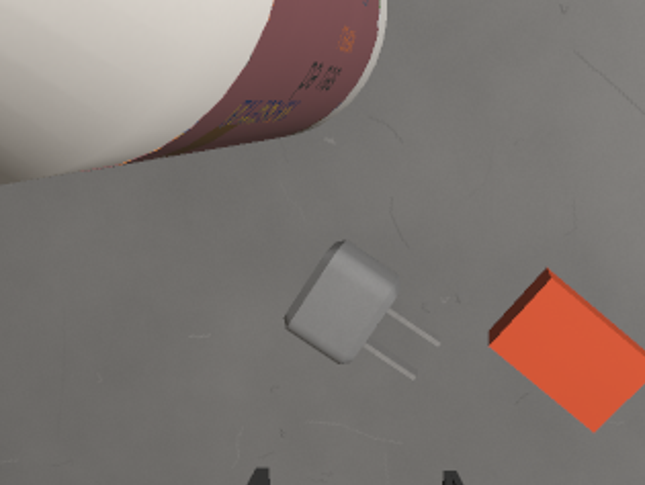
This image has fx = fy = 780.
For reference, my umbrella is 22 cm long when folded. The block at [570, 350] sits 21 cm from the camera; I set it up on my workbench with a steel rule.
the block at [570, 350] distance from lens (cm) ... 21
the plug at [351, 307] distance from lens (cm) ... 21
